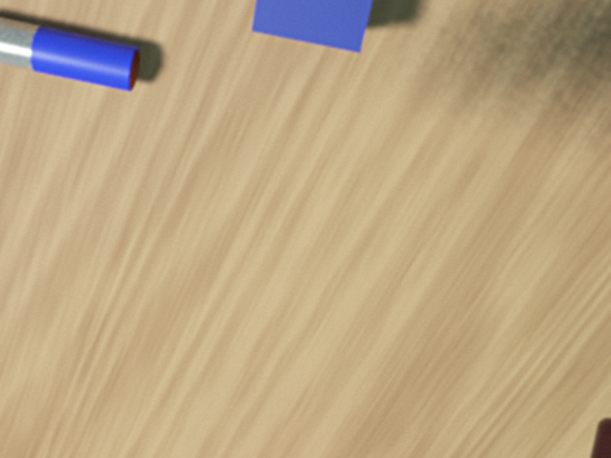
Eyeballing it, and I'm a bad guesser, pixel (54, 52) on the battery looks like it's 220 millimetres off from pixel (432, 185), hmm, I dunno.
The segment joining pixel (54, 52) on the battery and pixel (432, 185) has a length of 134 millimetres.
